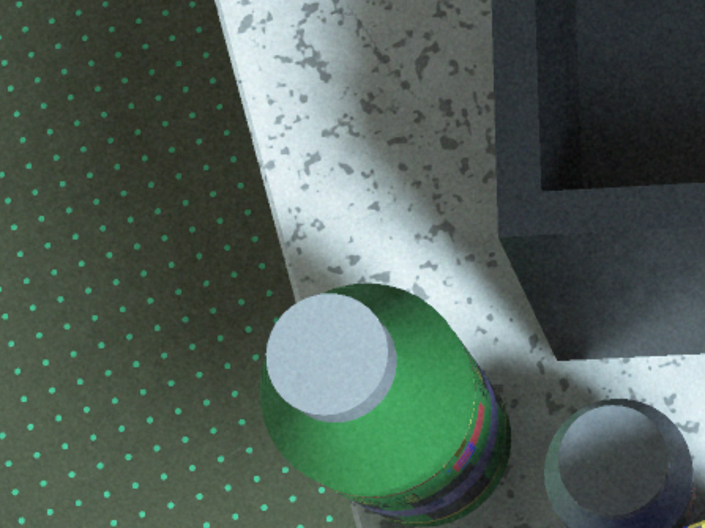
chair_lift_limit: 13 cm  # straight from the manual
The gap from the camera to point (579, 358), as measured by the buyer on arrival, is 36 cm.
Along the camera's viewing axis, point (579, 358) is 36 cm out.
